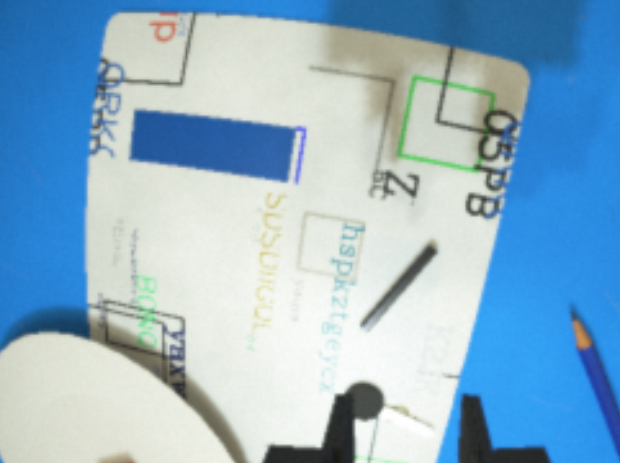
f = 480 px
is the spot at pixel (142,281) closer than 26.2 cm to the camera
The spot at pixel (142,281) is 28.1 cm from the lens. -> no
